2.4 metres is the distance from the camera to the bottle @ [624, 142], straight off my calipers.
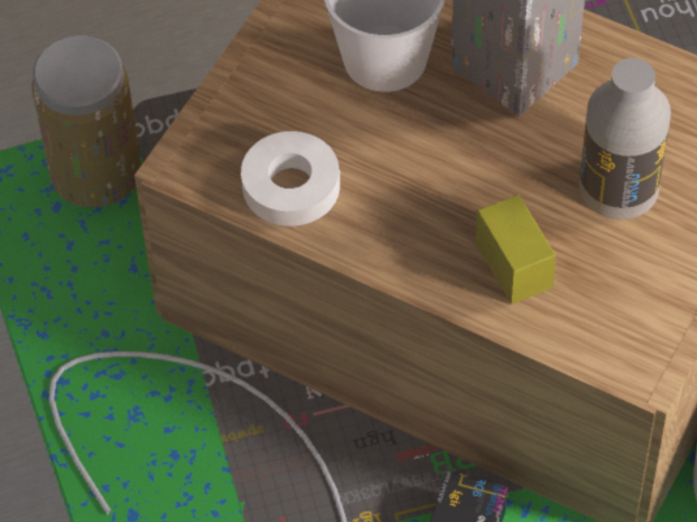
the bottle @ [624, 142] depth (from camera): 2.4 metres.
